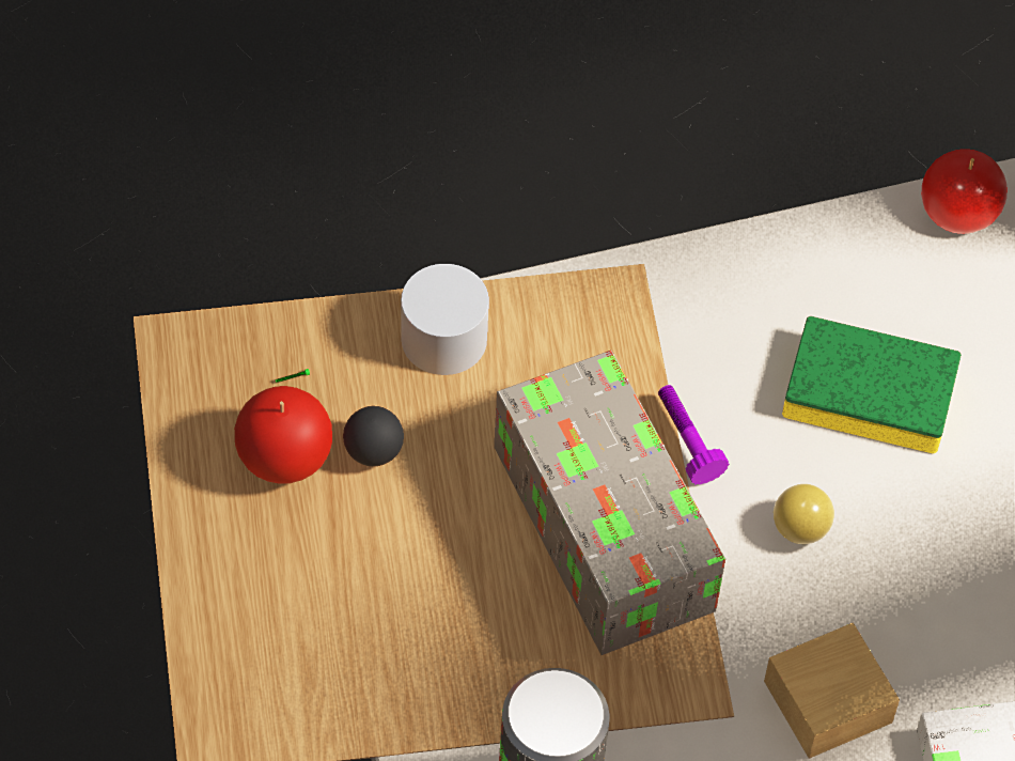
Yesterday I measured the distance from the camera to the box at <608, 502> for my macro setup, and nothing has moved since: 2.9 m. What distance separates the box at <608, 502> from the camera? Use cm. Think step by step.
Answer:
Depth: about 290.0 cm (your figure)
So the depth is 290.0 cm.
